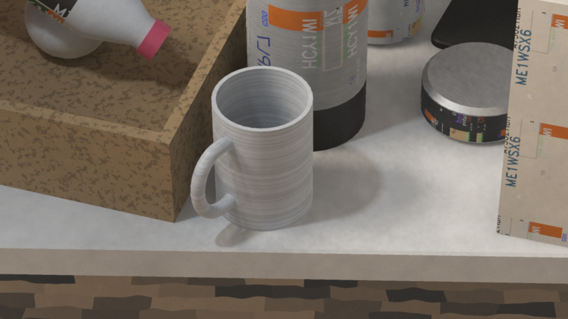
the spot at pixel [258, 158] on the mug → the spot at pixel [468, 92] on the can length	0.6 feet
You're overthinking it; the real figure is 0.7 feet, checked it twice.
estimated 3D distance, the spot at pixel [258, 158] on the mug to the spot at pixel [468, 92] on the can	0.7 feet
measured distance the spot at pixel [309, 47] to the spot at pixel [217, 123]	0.3 feet
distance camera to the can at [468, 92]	5 feet
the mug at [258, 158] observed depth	4.7 feet
